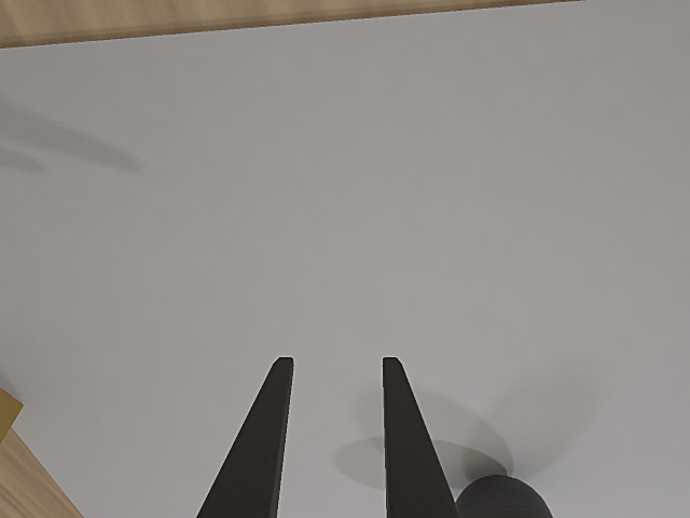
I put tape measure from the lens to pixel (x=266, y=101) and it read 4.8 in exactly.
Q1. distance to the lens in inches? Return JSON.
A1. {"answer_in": 4.8}

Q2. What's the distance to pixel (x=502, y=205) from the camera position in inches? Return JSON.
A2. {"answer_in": 5.4}

